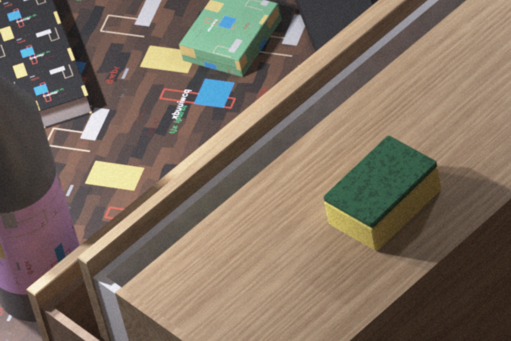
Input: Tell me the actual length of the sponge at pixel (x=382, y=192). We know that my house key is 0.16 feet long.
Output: Probably 0.3 feet.
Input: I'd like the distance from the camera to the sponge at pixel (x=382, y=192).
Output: It's 8.9 feet away.
